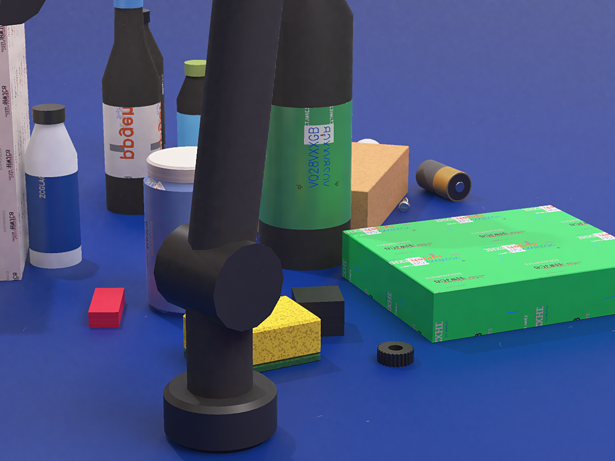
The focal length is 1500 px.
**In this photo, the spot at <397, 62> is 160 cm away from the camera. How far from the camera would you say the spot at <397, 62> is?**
Using the given value, 160 cm.

